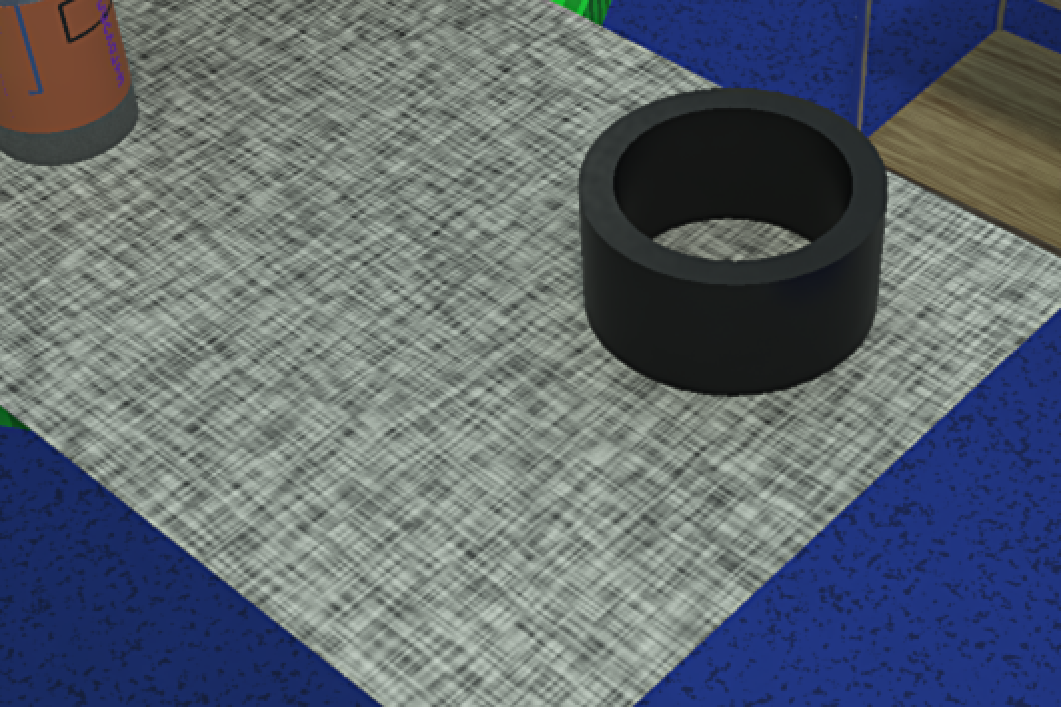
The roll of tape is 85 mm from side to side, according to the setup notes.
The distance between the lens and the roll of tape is 607 mm.
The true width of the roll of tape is 85 mm.
